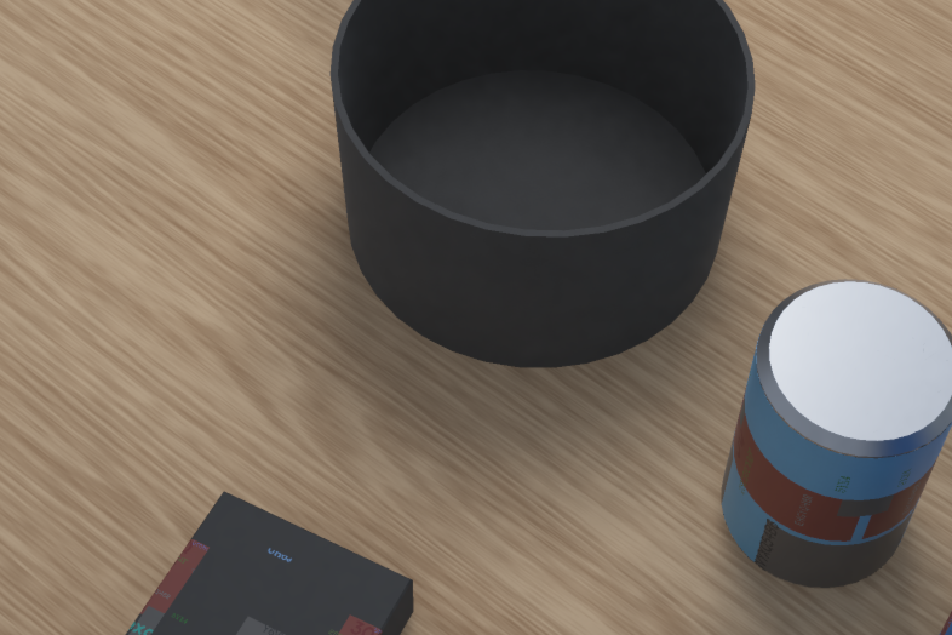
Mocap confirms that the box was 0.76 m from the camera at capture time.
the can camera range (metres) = 0.724
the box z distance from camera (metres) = 0.76
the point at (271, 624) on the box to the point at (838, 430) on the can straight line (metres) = 0.253
